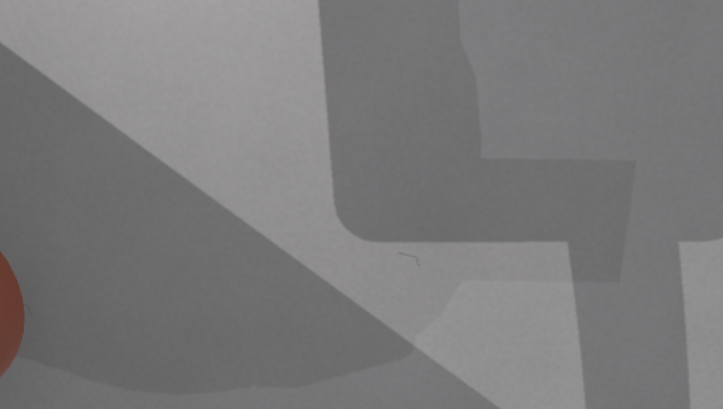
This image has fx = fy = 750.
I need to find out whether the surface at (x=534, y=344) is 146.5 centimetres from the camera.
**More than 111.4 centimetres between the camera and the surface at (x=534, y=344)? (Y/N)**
N

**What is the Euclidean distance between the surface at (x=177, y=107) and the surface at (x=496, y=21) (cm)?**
4.5 centimetres

